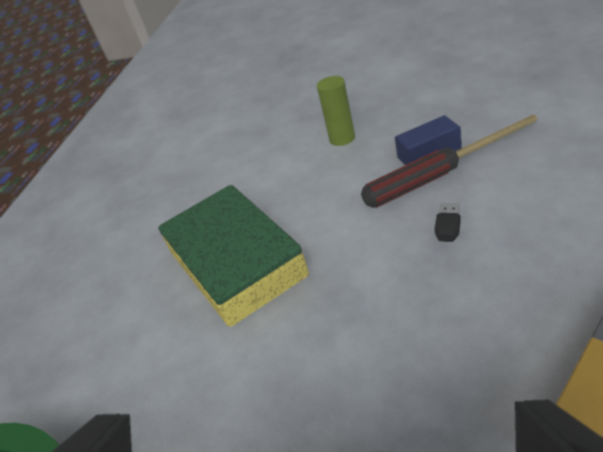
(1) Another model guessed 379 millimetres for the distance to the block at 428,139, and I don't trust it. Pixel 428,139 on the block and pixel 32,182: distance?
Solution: Straight line: 368 millimetres.
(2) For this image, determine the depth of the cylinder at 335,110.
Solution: 444 millimetres or so.
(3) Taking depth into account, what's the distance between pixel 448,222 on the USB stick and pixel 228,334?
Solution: Straight line: 153 millimetres.
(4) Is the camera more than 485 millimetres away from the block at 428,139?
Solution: no
